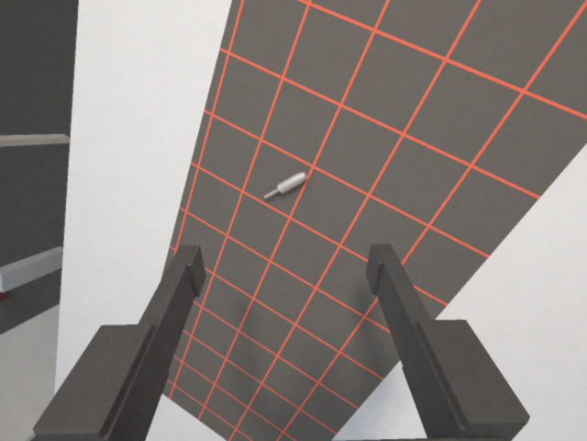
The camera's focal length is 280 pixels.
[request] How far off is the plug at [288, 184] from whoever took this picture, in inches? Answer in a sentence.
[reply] Measured from the camera, the plug at [288, 184] is 9.5 in away.
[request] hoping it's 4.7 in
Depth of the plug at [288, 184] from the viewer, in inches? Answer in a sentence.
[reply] In camera coordinates, the plug at [288, 184] has a depth of 9.5 in.
